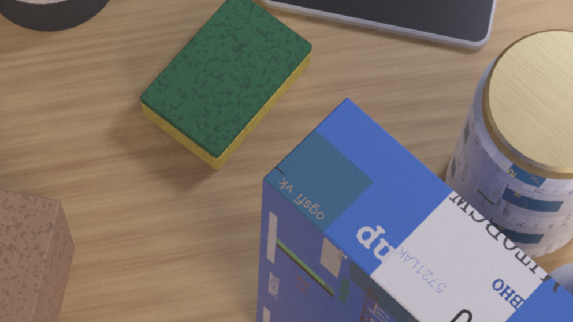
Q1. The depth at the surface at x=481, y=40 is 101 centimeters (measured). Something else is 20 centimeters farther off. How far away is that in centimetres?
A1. 121 centimeters.

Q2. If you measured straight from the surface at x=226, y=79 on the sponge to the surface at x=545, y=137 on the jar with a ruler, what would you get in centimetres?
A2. 22 centimeters.

